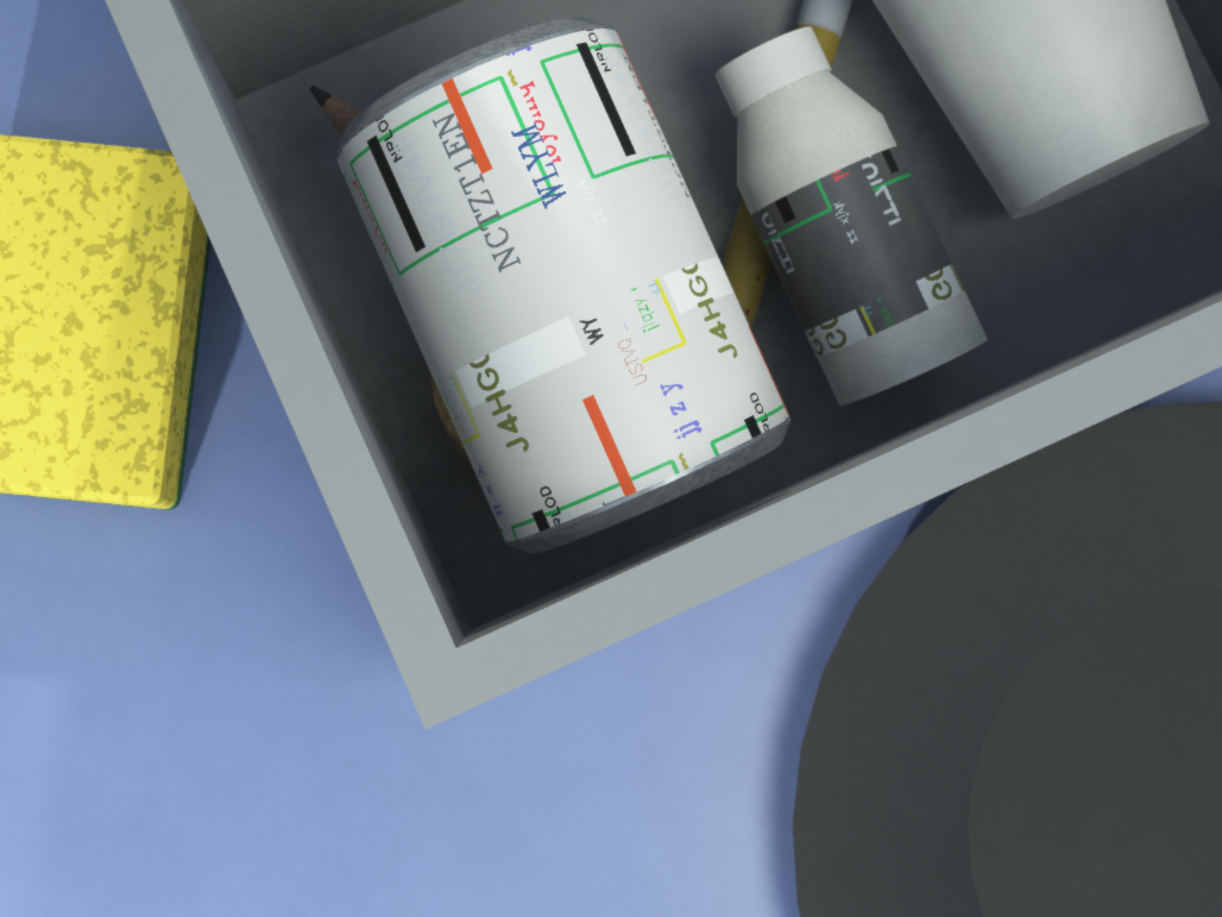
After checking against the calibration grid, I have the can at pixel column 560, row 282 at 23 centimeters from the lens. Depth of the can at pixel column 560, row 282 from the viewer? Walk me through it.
Distance from the camera = 23.0 cm (given)
There's nothing to calculate: the depth is 23.0 cm.
